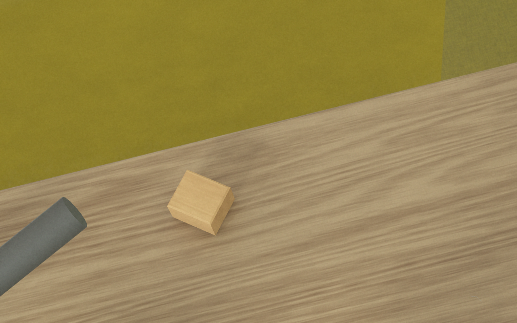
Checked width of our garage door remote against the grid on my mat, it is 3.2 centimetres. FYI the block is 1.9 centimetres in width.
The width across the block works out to 1.9 centimetres.
